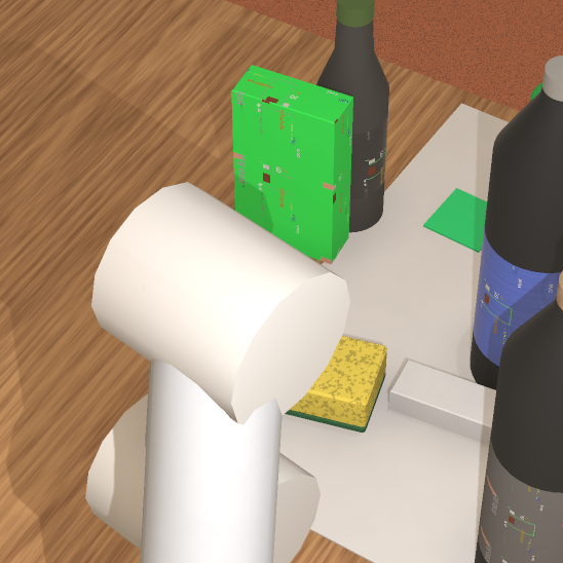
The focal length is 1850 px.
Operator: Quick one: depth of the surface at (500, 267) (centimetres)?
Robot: 136.8
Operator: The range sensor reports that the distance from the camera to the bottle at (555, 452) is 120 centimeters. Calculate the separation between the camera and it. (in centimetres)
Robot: 120
